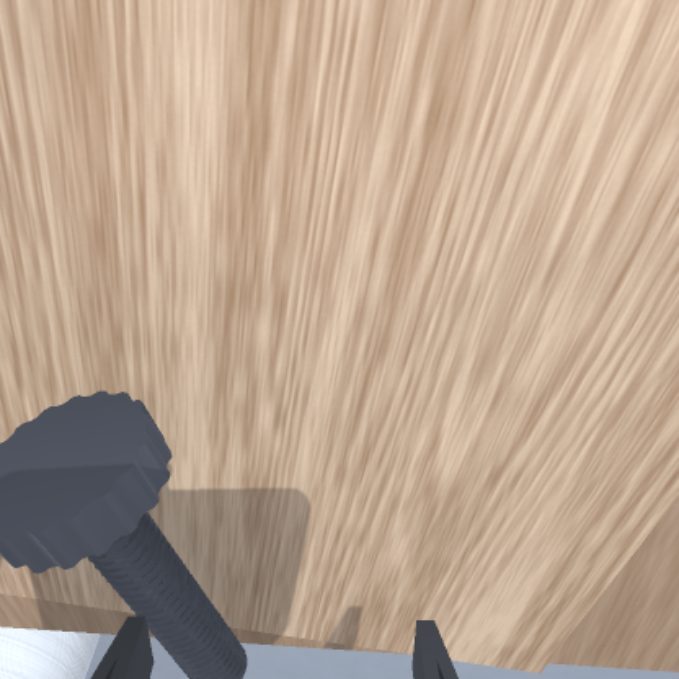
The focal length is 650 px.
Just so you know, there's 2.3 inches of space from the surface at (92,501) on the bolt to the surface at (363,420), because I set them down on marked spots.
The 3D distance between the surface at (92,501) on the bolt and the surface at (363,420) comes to 2.3 inches.
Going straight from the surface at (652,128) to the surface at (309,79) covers 2.1 inches.
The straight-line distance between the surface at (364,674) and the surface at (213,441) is 61.7 inches.
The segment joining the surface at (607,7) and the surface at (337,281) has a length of 2.3 inches.
